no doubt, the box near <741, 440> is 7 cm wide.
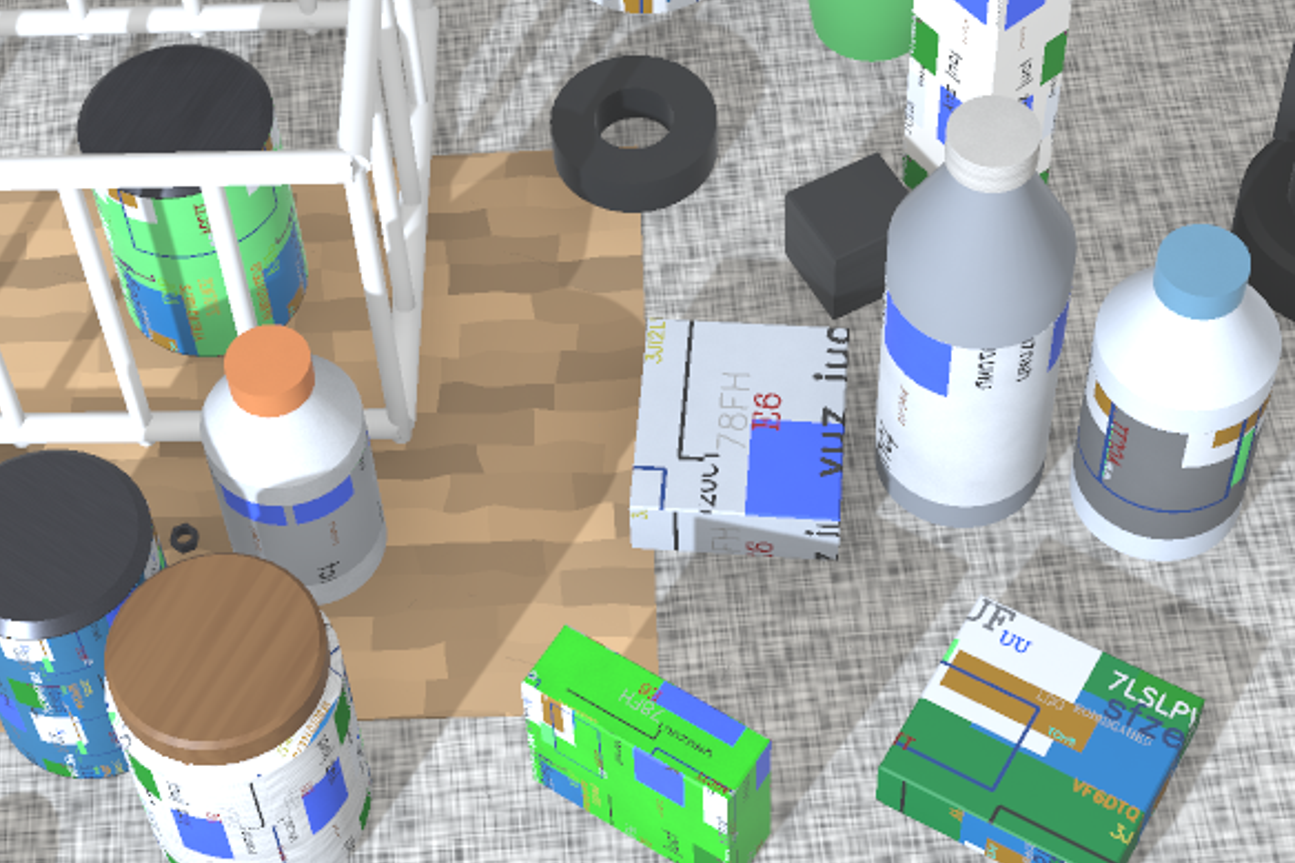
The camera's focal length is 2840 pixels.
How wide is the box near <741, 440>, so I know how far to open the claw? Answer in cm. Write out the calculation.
Physical size: about 7.0 cm, as given
So the width is 7.0 cm.
